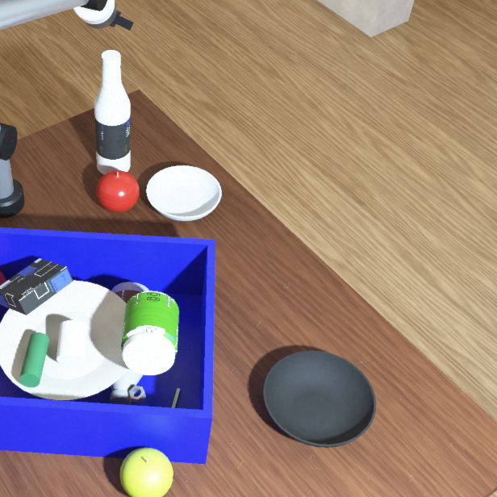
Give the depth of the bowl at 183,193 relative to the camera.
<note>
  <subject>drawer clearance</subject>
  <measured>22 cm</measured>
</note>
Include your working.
Actual span: about 12.6 cm
Opposite edges: (147, 193), (221, 193)
Span in the image = 221 - 147 = 74 px
Focal length: about 830 px
Distance from the camera = focal length * actual span / span in the image = 830 * 12.6 / 74 = 141.3 cm
